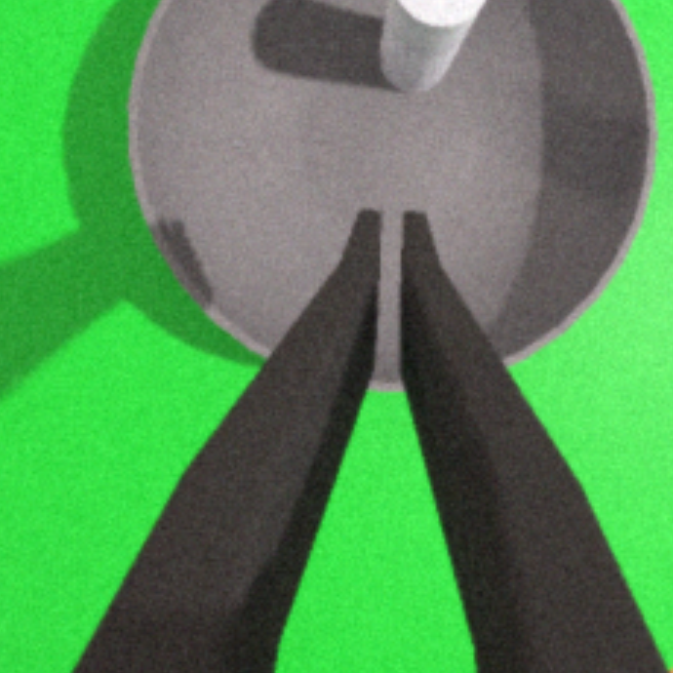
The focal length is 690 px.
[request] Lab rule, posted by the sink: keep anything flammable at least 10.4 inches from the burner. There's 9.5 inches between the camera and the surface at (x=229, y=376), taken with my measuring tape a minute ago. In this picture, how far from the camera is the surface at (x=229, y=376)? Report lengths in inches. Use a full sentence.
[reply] In camera coordinates, the surface at (x=229, y=376) has a depth of 9.5 inches.
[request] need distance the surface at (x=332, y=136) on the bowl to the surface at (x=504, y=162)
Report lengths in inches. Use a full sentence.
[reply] The segment joining the surface at (x=332, y=136) on the bowl and the surface at (x=504, y=162) has a length of 2.4 inches.
